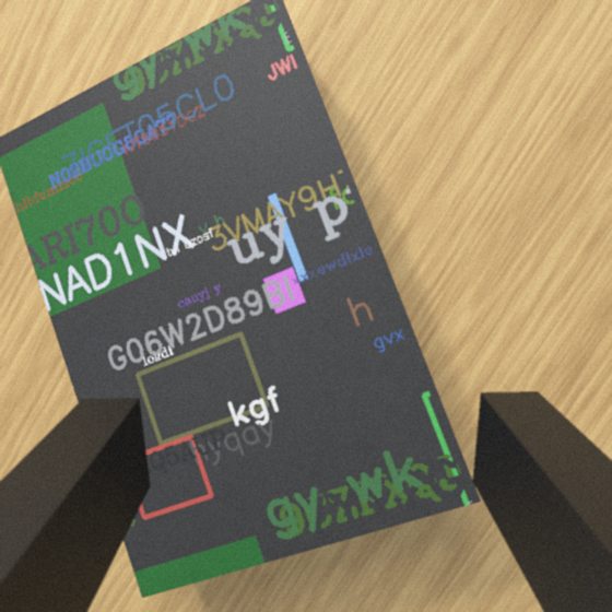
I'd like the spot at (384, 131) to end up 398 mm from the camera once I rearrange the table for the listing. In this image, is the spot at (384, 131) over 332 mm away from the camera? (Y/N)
N
